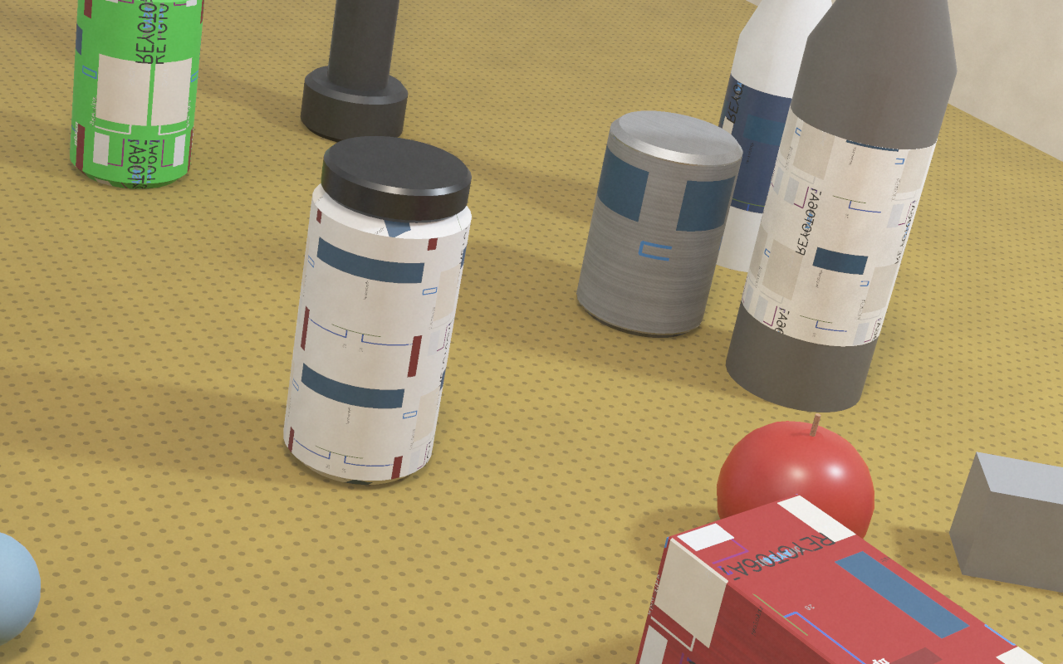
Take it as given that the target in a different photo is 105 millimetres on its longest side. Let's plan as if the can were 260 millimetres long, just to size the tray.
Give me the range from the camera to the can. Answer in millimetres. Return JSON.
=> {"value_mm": 888}
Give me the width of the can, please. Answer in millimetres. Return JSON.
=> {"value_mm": 72}
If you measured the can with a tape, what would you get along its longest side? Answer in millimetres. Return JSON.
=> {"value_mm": 125}
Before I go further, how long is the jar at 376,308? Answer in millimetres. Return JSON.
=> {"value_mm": 153}
